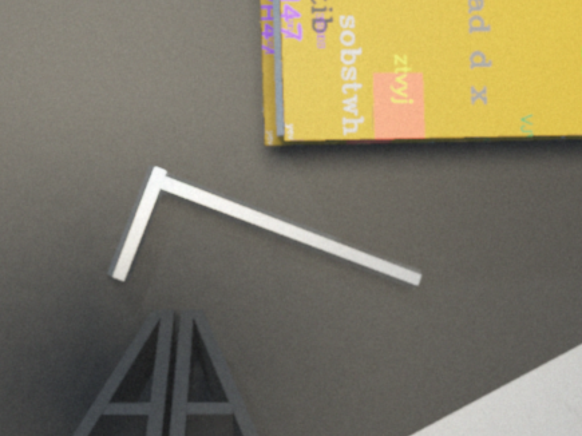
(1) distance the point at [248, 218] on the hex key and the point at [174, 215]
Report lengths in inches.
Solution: approx. 0.5 inches
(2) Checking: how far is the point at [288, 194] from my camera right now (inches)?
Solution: approx. 5.4 inches
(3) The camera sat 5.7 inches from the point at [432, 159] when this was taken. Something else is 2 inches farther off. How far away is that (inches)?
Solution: 7.7 inches
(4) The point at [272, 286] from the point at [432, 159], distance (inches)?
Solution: approx. 1.4 inches
